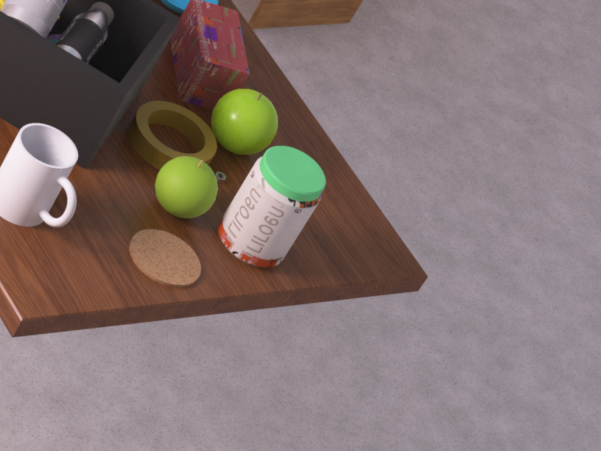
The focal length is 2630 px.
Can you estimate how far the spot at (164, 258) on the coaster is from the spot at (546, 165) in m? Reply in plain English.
Straight-line distance, the spot at (164, 258) on the coaster to the spot at (546, 165): 2.27 metres.
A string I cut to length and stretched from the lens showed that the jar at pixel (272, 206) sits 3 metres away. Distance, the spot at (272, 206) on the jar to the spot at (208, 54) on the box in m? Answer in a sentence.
The Euclidean distance from the spot at (272, 206) on the jar to the spot at (208, 54) on the box measures 0.29 metres.
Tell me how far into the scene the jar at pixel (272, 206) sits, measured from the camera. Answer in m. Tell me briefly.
The jar at pixel (272, 206) sits 3 metres from the camera.
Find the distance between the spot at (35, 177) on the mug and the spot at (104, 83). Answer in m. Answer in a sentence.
Between the spot at (35, 177) on the mug and the spot at (104, 83), the distance is 0.16 metres.
